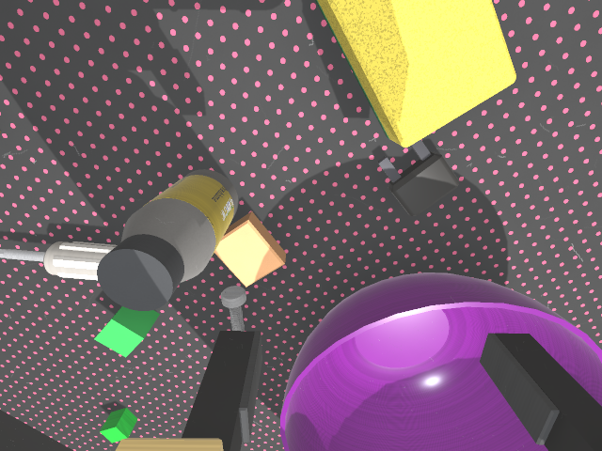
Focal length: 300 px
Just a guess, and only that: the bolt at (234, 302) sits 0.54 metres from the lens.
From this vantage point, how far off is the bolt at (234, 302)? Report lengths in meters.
0.23 metres
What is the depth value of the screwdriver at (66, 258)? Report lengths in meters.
0.21 metres
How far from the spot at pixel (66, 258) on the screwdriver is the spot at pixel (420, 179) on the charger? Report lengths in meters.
0.24 metres
